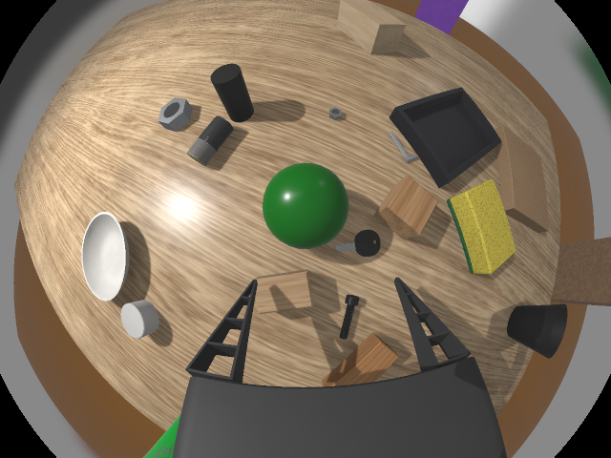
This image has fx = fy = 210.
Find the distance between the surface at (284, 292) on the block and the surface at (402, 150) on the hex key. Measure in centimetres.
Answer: 18.6 centimetres
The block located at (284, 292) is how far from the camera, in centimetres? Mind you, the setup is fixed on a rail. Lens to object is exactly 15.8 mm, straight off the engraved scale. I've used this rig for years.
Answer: About 15.8 centimetres, going by the photo. Is 15.8 mm a typo?
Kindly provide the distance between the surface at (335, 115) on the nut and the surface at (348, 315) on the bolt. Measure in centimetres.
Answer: 20.1 centimetres
